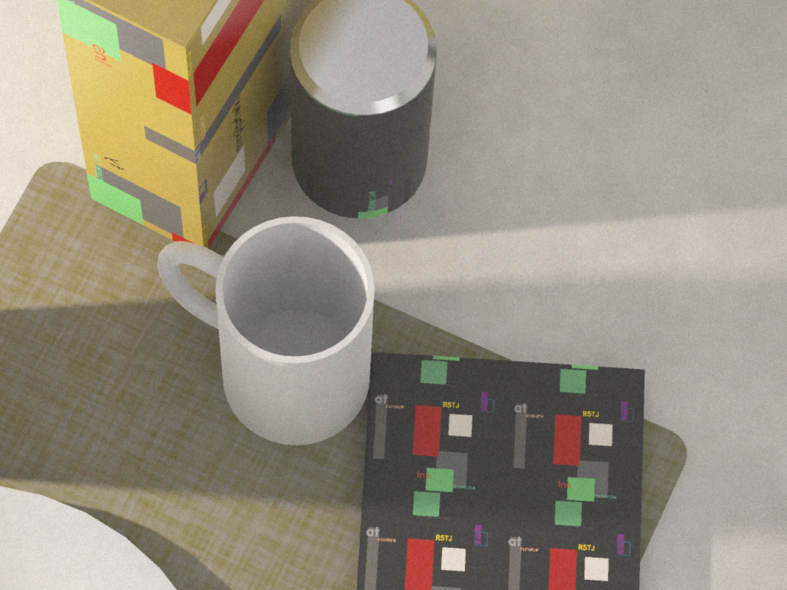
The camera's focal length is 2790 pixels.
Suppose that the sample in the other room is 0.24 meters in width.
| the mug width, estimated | 0.08 meters |
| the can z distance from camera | 1.24 meters |
